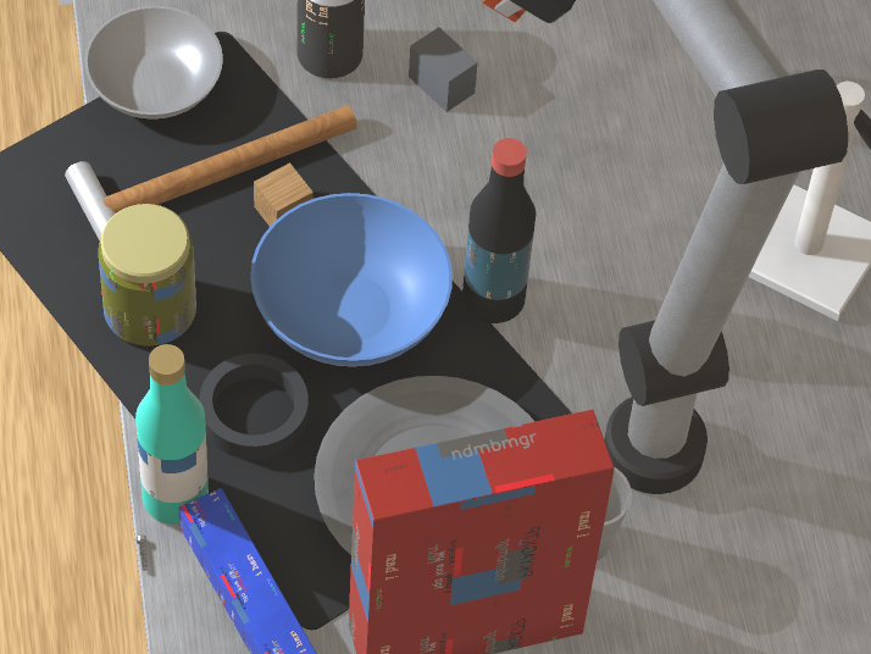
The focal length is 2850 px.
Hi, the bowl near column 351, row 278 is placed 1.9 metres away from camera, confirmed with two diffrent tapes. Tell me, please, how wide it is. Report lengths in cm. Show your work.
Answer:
Depth ~ 190.0 cm (given)
Edge pixels: (266, 321), (437, 235)
Apparent size = sqrt((437 - 266)**2 + (321 - 235)**2) = 191 px
Actual size = depth * apparent size / focal length = 190.0 * 191 / 2850 = 12.7 cm
